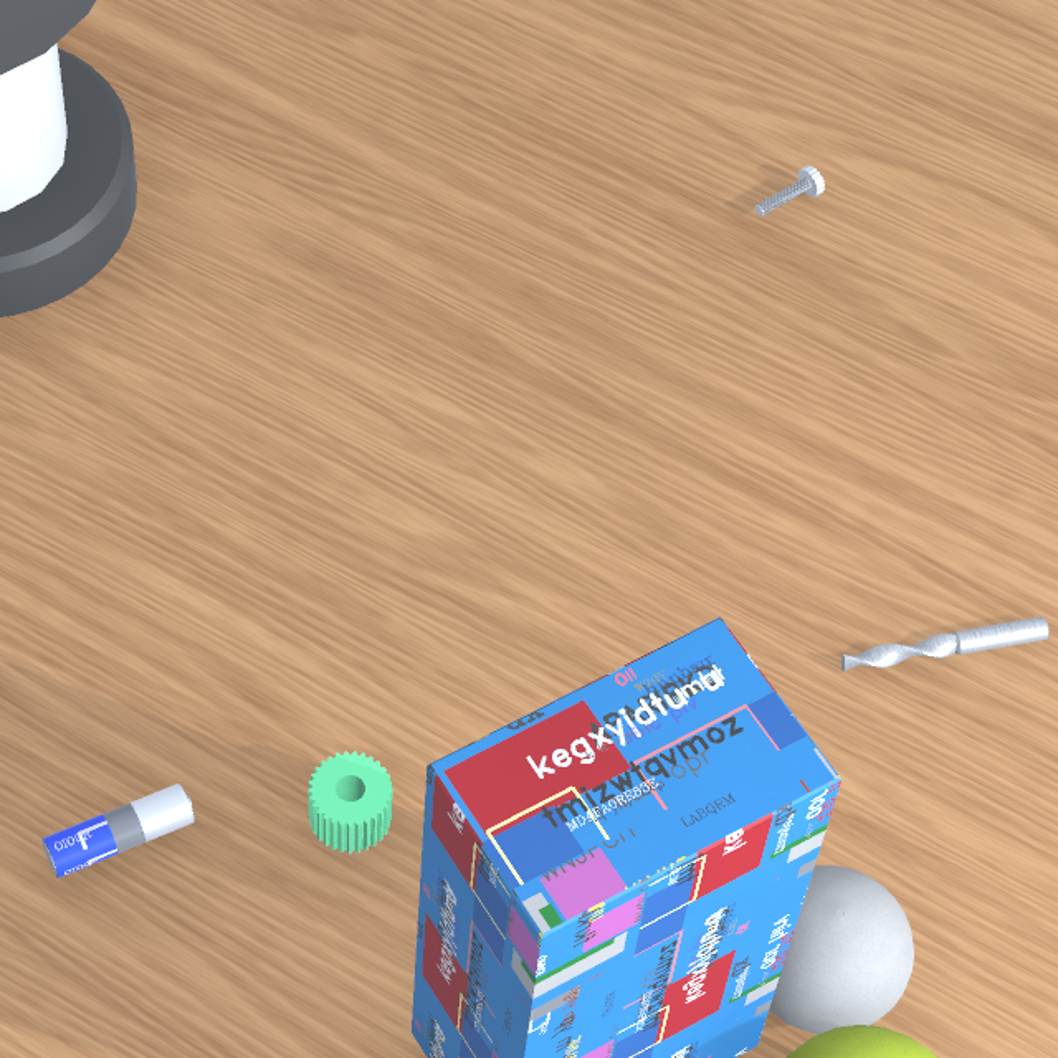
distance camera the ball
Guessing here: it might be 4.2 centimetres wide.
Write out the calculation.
True size ≈ 4.0 cm
Edge pixels: (793, 938), (909, 975)
Apparent size = √((909 - 793)² + (975 - 938)²) = 122 px
Focal length ≈ 2910 px
Distance = focal length × true size / apparent size = 2910 × 4.0 / 122 = 95.4 cm
